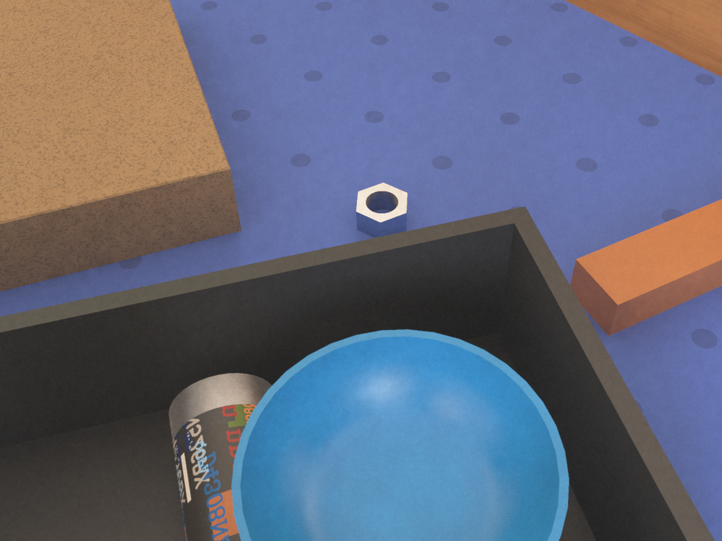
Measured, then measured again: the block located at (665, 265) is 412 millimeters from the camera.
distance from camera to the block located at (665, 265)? 412 millimeters
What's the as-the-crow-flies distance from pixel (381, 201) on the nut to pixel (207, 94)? 149 millimeters
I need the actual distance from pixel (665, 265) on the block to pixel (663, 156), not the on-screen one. 108 millimeters
